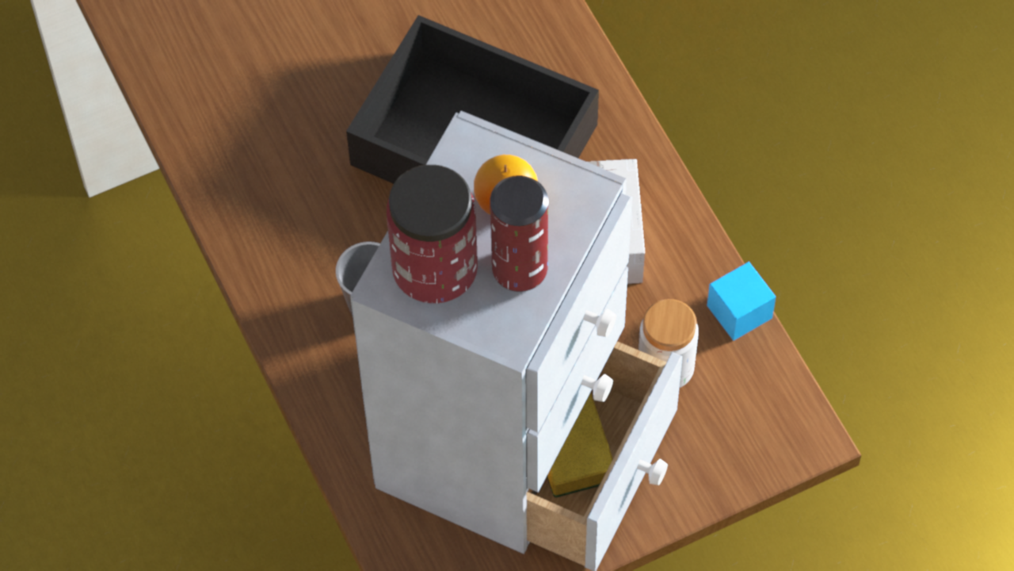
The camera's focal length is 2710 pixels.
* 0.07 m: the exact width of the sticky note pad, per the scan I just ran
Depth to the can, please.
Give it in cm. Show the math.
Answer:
Real span ≈ 5.2 cm
Endpoints: (491, 233), (547, 233)
Apparent span = 547 - 491 = 56 px
Depth = focal length * real span / apparent span = 2710 * 5.2 / 56 = 251.6 cm
